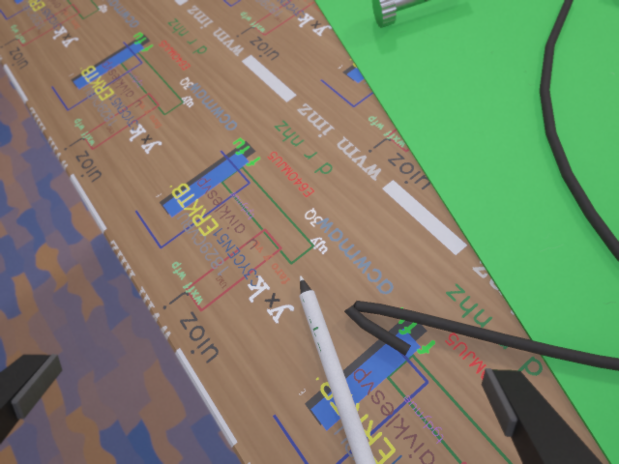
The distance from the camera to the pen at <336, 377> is 0.202 meters.
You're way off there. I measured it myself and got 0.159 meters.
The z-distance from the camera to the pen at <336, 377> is 0.159 meters.
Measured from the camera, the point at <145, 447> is 0.671 meters away.
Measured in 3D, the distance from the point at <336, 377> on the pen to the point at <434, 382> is 0.038 meters.
